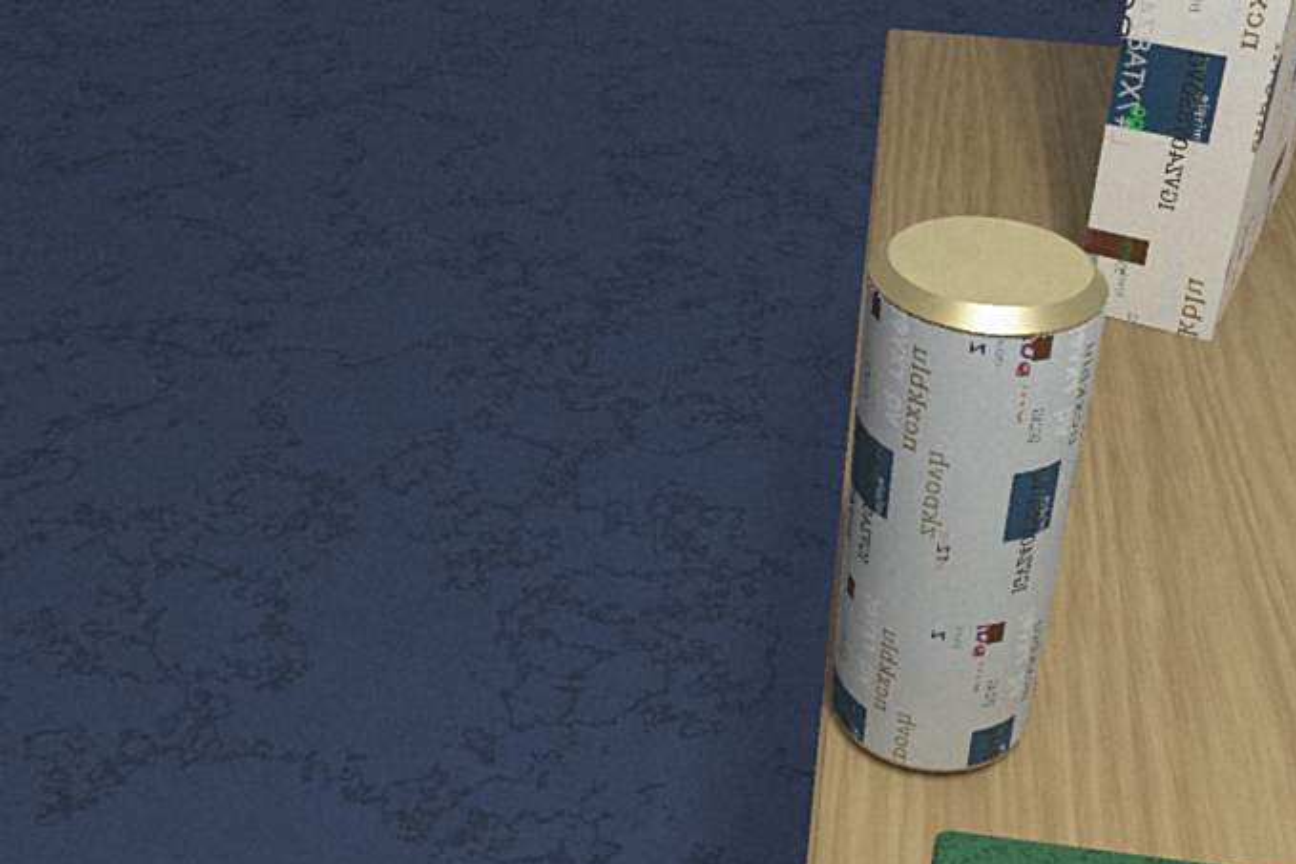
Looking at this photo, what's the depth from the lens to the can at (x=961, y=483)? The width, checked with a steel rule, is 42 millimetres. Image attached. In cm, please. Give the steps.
Physical size = 4.2 cm, as given
Edge pixels: (849, 484), (1068, 504)
Apparent size = sqrt((1068 - 849)**2 + (504 - 484)**2) = 220 px
Focal length ~ 1460 px
Depth = focal length * physical size / apparent size = 1460 * 4.2 / 220 = 27.9 cm
